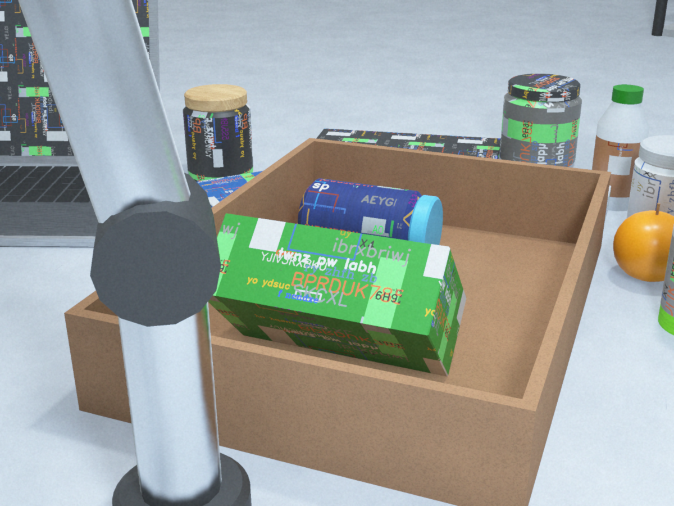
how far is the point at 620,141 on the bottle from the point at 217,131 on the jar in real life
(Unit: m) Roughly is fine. 0.42 metres
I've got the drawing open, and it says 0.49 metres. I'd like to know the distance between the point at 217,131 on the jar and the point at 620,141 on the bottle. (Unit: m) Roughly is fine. 0.49 metres
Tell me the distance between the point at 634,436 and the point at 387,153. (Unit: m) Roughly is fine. 0.46 metres
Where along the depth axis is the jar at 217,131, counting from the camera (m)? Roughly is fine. 1.1 metres
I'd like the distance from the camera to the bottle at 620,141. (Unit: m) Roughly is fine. 1.01 metres
